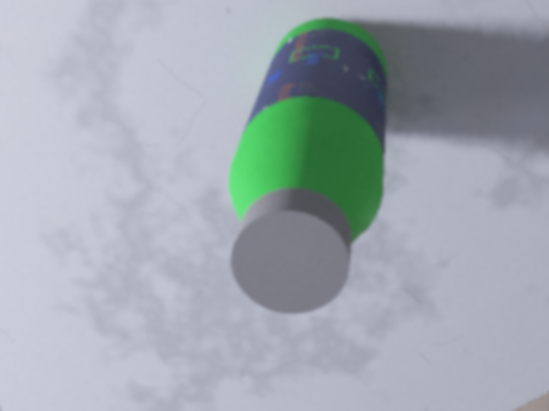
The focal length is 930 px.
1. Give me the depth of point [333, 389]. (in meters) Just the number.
0.434
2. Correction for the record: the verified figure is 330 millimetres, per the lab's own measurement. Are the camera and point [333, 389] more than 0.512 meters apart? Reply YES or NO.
NO
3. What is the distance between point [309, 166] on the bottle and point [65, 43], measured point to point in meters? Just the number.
0.122
